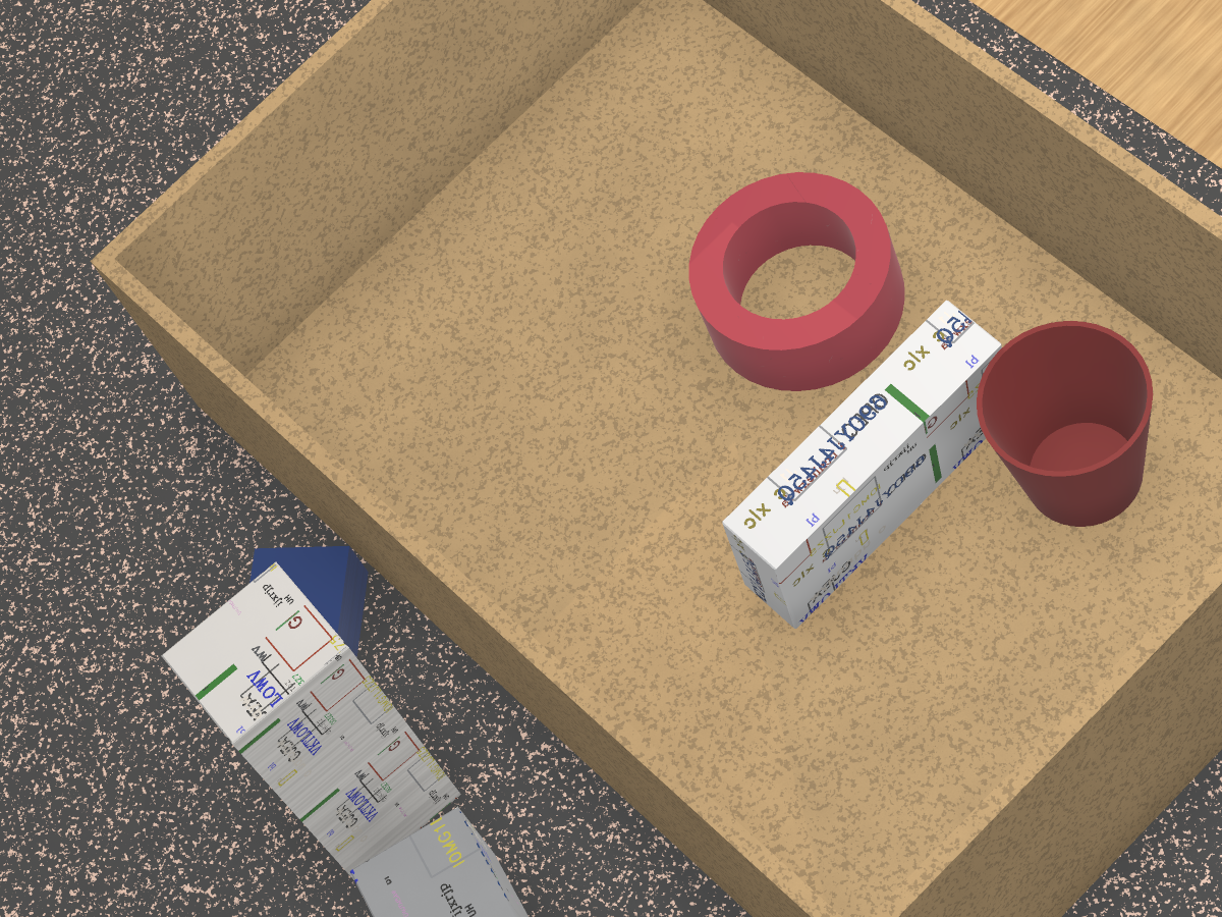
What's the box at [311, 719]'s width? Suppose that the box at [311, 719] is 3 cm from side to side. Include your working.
Actual span = 3.0 cm, as given
There's nothing to calculate: the width is 3.0 cm.
